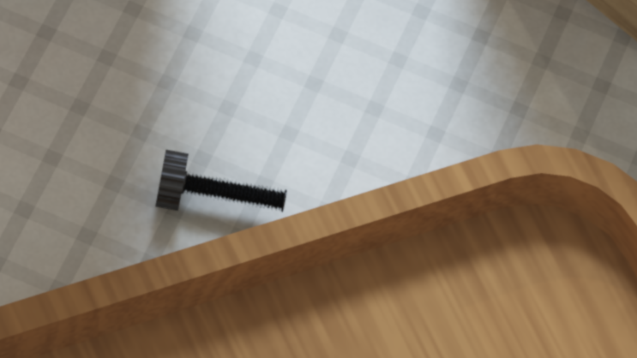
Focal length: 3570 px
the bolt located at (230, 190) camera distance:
0.58 m
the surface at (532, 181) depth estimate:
0.59 m
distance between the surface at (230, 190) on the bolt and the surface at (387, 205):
0.03 m
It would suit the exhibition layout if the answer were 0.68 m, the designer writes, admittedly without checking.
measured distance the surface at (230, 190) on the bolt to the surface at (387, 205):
0.03 m
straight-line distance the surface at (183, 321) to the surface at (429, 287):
0.04 m
